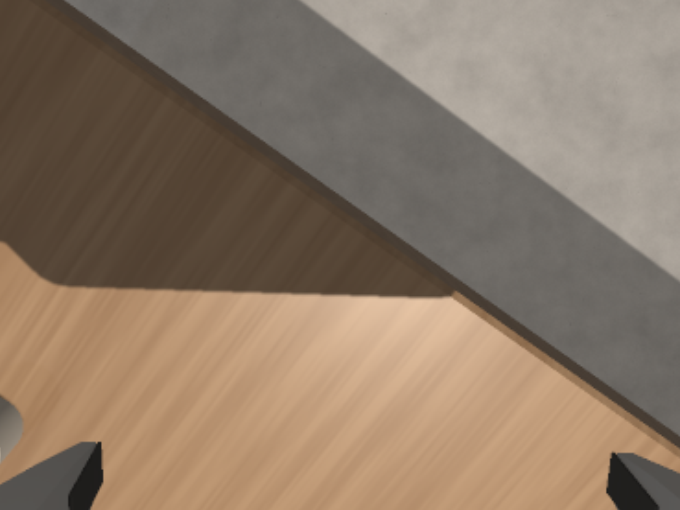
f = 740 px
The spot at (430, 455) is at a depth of 21.5cm.
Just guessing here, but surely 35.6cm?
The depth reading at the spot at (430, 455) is 21.5cm.
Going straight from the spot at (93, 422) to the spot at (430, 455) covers 9.8cm.
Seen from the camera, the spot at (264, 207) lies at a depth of 19.6cm.
